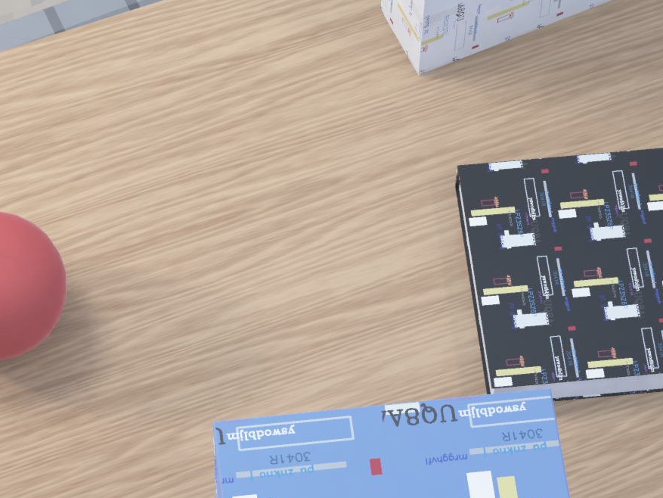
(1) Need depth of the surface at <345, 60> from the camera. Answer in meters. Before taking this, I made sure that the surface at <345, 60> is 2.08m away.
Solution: 2.08m
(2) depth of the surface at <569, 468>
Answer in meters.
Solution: 1.93m
